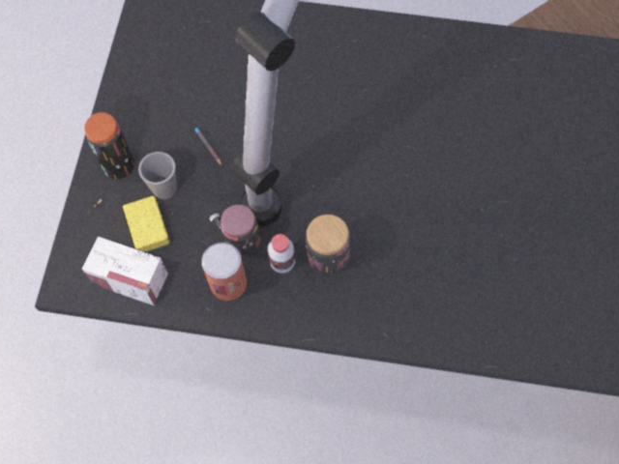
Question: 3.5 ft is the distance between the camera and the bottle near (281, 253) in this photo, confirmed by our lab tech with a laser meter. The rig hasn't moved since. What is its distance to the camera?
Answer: 3.5 ft

